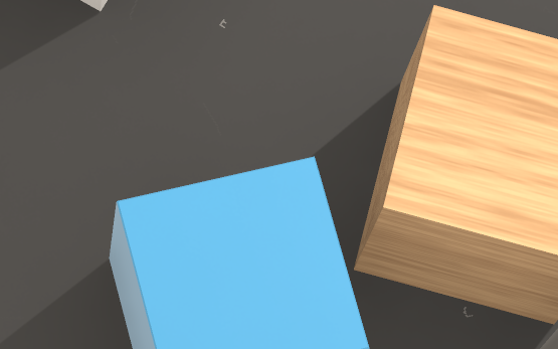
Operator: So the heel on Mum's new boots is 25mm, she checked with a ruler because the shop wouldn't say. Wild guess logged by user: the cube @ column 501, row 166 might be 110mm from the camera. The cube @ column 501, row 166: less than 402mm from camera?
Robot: No.
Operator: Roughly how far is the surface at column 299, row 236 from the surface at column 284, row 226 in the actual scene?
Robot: 4mm.
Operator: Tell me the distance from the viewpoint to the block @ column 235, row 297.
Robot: 549mm.
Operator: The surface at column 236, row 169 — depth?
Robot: 608mm.
